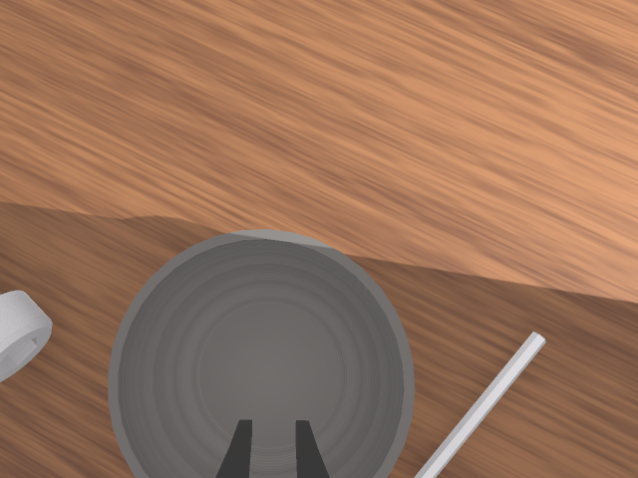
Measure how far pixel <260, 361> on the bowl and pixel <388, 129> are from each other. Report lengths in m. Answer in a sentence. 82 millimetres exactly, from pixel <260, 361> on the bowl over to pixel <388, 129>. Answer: The straight-line distance between pixel <260, 361> on the bowl and pixel <388, 129> is 0.082 m.
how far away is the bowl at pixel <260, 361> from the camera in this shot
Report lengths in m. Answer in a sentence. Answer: The z-distance from the camera to the bowl at pixel <260, 361> is 0.189 m.
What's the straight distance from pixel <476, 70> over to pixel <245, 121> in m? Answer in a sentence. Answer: A straight line from pixel <476, 70> to pixel <245, 121> would be 0.075 m long.
